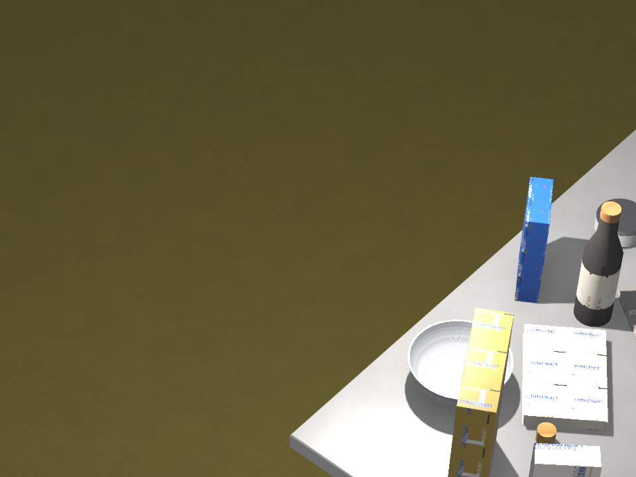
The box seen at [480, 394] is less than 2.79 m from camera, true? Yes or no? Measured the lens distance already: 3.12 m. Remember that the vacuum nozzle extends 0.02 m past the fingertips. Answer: no
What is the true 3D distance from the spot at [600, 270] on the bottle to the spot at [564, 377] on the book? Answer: 0.17 m
